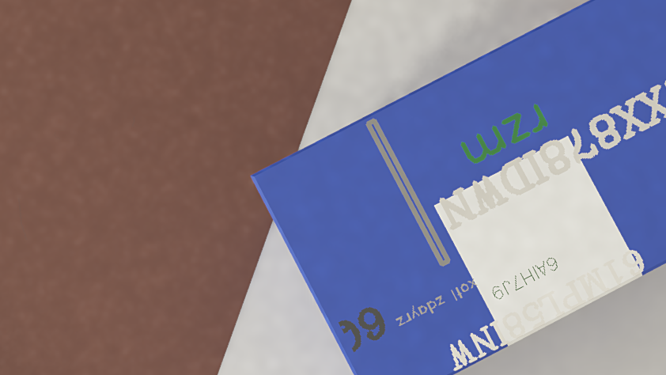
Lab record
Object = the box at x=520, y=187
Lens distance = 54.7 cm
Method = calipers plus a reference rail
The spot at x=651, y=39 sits 55.2 cm from the camera.
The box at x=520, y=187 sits 54.7 cm from the camera.
